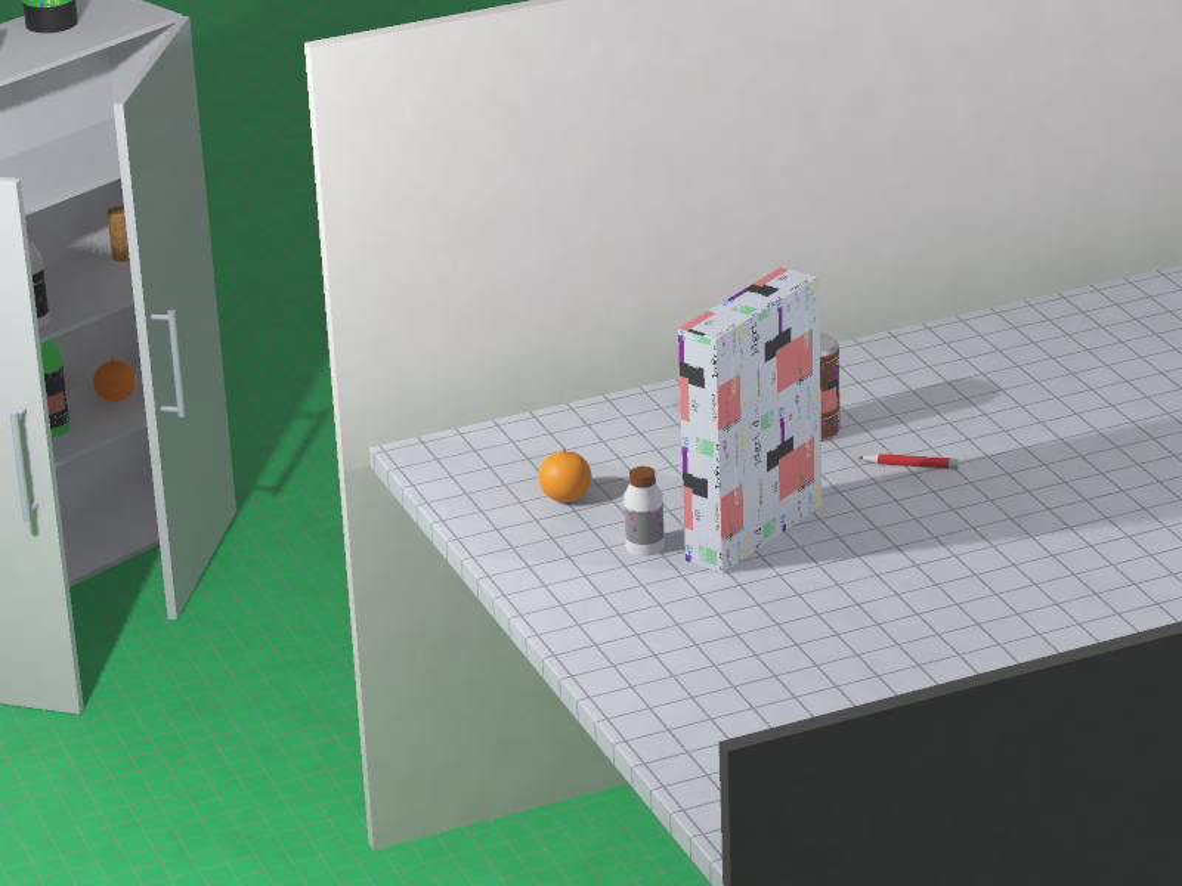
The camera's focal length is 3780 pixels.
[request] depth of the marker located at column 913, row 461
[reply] 456 centimetres
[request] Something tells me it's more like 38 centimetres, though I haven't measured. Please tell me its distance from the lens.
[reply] 456 centimetres
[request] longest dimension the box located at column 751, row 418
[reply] 31 centimetres
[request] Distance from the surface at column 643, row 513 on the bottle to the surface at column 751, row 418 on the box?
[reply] 17 centimetres
